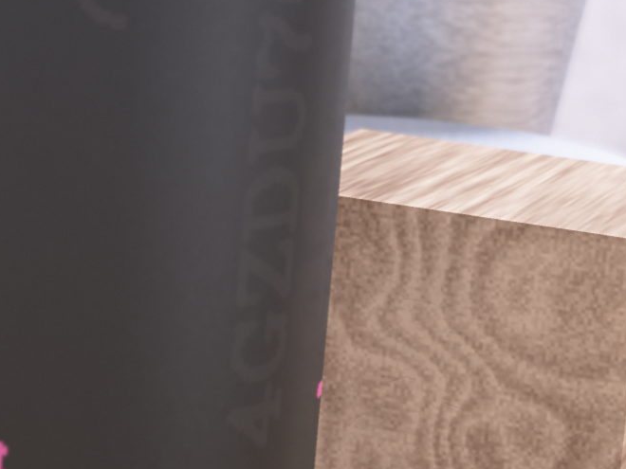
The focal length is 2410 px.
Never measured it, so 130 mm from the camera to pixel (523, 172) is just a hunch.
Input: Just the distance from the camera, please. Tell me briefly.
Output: Approximately 314 mm.
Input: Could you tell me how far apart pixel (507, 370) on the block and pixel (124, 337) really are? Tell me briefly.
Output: Around 105 mm, point to point.
